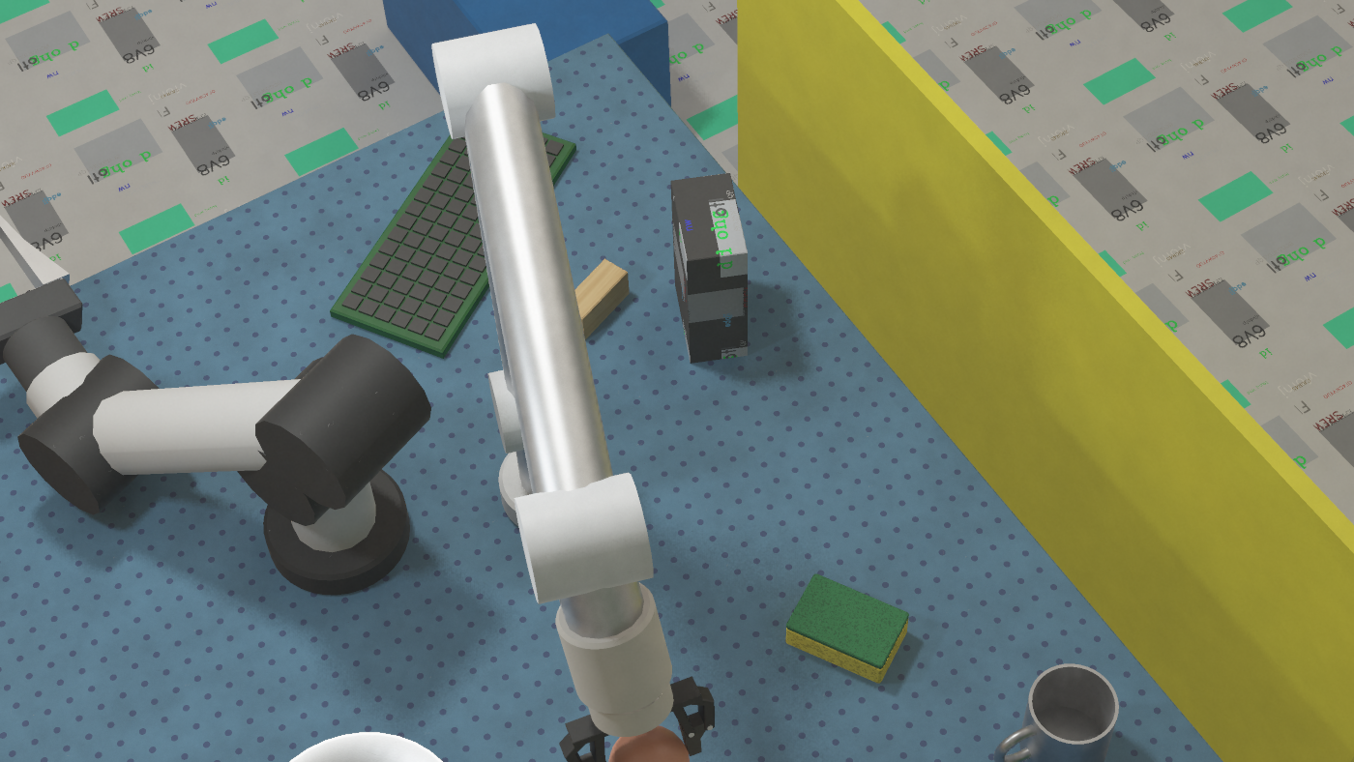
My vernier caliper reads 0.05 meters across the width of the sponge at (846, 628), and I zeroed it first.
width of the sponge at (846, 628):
0.05 meters
